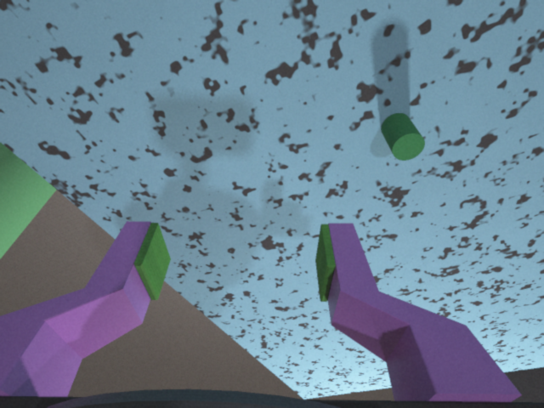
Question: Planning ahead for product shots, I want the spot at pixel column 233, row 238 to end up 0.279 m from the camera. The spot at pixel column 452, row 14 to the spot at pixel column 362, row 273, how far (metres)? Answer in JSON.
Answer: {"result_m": 0.126}

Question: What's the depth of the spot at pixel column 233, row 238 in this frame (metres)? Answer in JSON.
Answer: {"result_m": 0.23}

